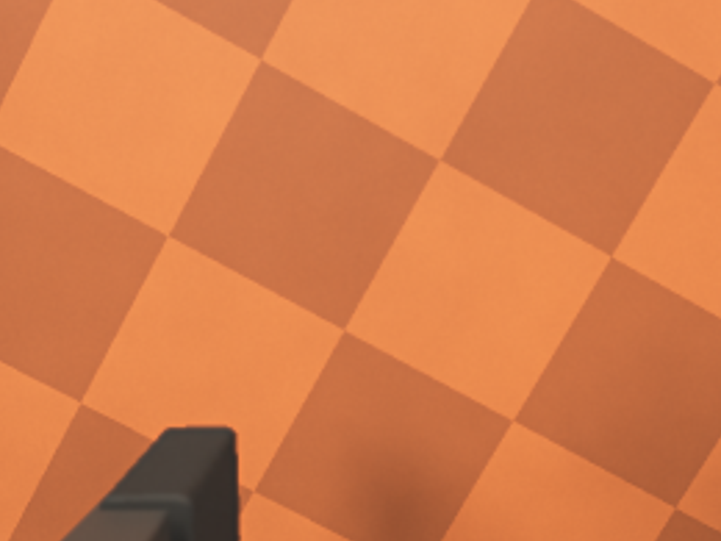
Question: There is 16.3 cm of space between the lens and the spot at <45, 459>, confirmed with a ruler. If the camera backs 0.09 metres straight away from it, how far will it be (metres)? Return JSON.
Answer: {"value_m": 0.253}

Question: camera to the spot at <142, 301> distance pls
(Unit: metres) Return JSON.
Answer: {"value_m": 0.153}

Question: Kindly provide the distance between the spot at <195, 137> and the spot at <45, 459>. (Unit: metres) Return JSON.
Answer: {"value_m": 0.074}

